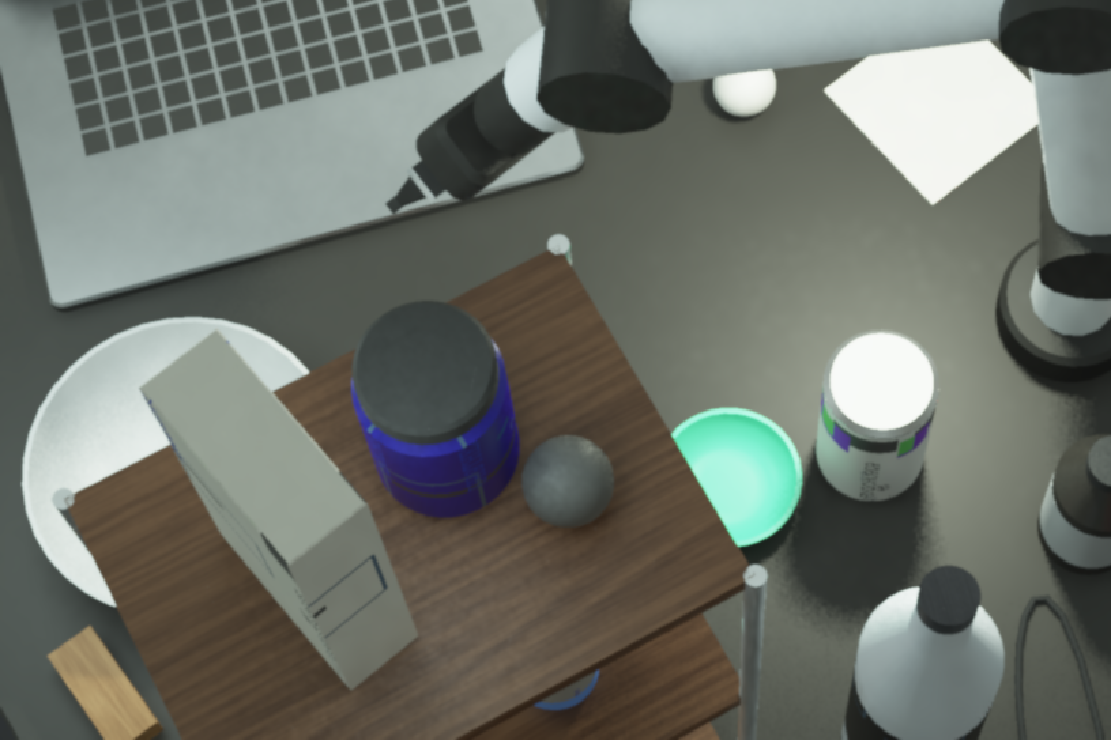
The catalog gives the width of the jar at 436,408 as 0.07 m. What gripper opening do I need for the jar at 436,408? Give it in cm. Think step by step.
True span = 7.0 cm, as given
No estimate is needed, so the answer is 7.0 cm.
